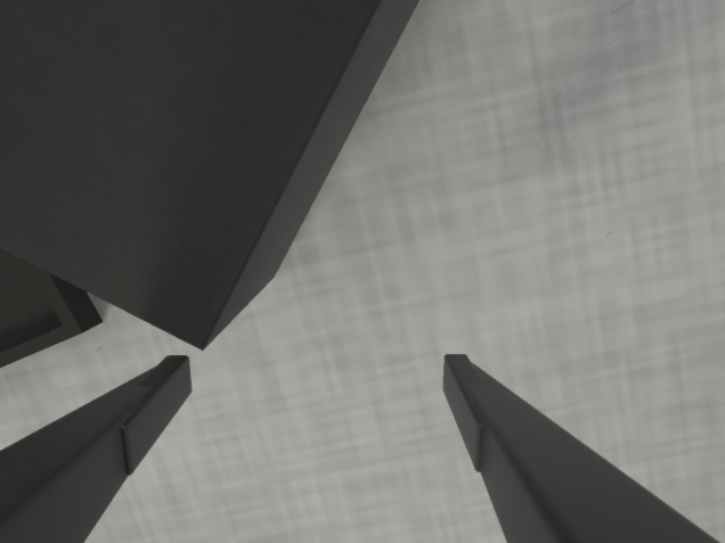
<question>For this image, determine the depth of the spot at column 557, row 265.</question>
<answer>Looks like 19 cm.</answer>
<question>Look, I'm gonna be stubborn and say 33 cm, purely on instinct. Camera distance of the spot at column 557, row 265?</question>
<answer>It's roughly 19 cm from the lens.</answer>
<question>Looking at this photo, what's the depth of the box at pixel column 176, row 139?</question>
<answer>It's 10 cm away.</answer>
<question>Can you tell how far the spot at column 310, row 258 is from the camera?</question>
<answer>Roughly 19 cm from the viewpoint.</answer>
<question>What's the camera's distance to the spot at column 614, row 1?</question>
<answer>I'd say 17 cm.</answer>
